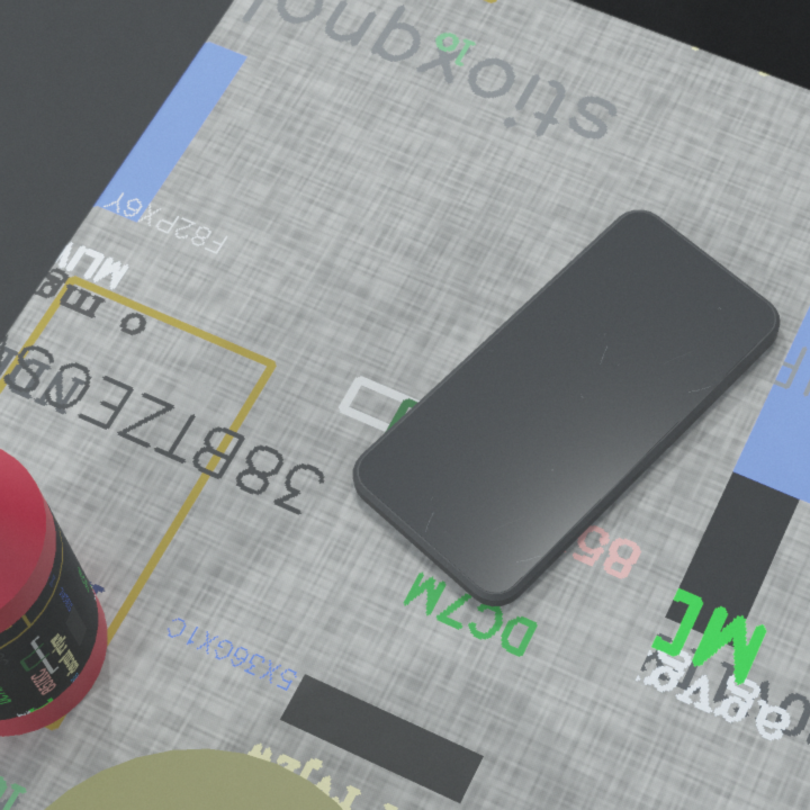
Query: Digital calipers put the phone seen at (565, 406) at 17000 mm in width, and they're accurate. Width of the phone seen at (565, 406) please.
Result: It looks closer to 68 mm, so I'd double-check that 17000 mm.
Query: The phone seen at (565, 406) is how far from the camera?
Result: It's roughly 615 mm from the lens.
